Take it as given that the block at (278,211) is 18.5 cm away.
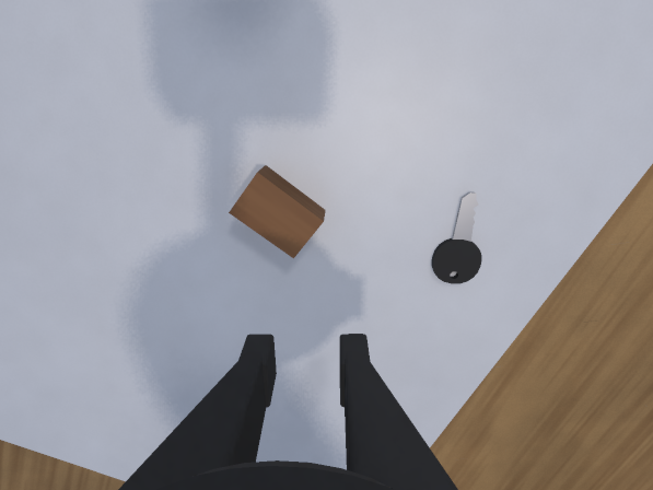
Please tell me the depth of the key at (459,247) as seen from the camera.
20.6 cm

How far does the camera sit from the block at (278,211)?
18.5 cm

